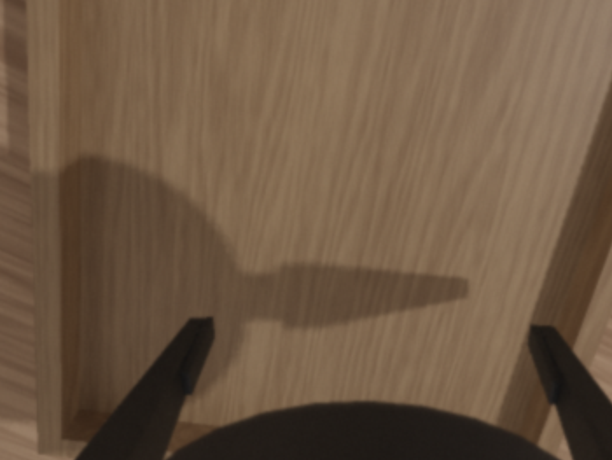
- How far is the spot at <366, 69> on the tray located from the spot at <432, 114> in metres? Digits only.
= 0.022
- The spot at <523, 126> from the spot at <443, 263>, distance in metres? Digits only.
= 0.047
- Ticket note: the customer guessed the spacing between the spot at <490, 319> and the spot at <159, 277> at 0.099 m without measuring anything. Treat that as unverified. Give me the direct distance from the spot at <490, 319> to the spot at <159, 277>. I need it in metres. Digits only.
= 0.102
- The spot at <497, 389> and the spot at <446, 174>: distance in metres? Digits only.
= 0.079
